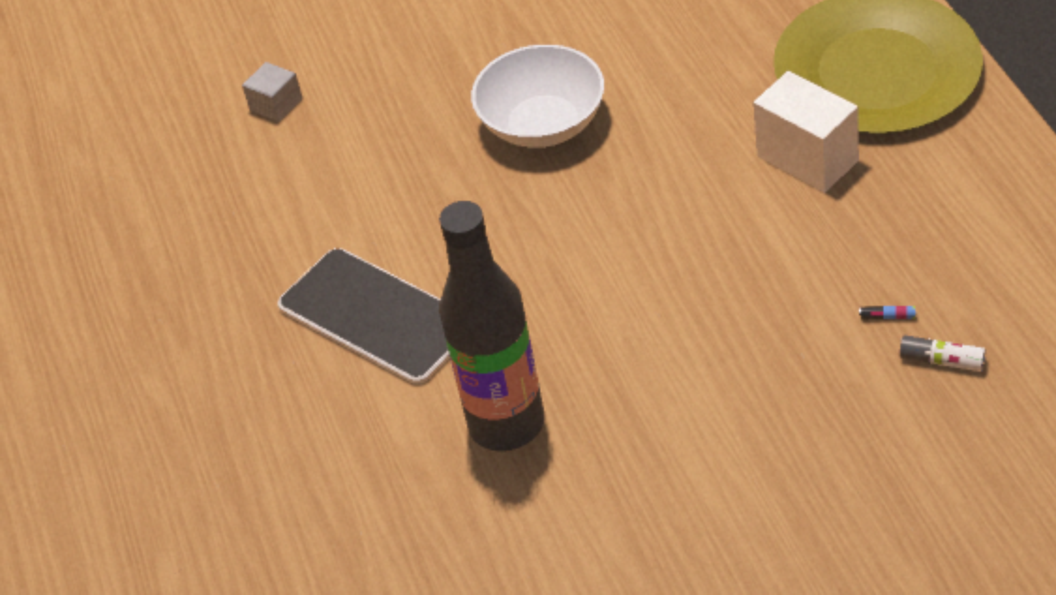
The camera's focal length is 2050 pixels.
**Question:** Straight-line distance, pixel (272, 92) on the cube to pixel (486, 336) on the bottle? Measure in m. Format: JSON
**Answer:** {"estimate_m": 0.45}

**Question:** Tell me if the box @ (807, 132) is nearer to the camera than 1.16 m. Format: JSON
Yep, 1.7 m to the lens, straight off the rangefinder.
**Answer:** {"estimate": false}

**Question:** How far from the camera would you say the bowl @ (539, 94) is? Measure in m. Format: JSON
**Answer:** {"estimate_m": 1.83}

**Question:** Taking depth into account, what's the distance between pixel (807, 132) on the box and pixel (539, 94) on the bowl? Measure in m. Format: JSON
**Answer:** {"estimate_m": 0.27}

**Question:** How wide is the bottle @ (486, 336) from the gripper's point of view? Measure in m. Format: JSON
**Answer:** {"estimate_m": 0.06}

